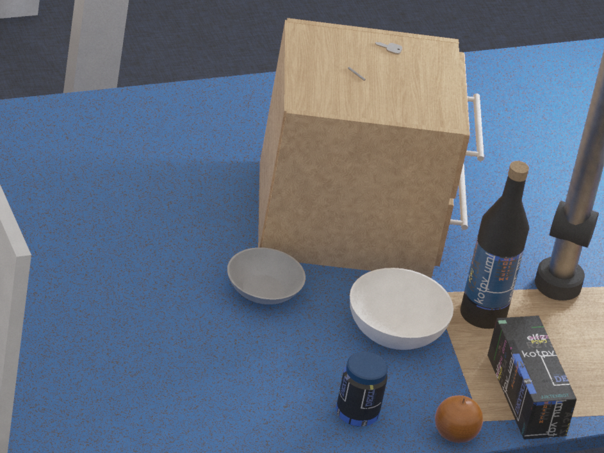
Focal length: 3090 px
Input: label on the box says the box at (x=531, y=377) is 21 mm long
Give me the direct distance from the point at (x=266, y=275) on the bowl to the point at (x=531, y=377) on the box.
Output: My estimate is 48 centimetres.
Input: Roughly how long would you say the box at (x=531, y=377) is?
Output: About 21 centimetres, going by the photo. Is 21 mm a typo?
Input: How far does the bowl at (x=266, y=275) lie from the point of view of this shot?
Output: Roughly 491 centimetres from the viewpoint.
